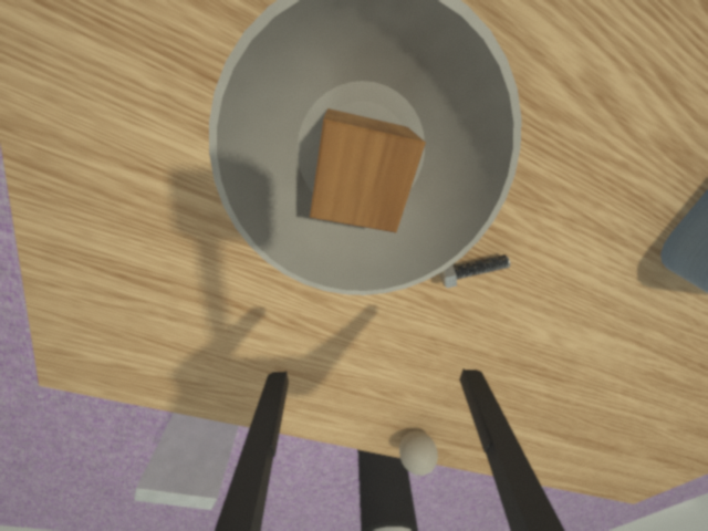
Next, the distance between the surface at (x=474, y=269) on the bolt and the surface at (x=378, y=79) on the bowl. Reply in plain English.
The direct distance between the surface at (x=474, y=269) on the bolt and the surface at (x=378, y=79) on the bowl works out to 12.5cm.

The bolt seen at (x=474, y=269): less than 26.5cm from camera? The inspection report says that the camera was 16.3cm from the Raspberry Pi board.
yes

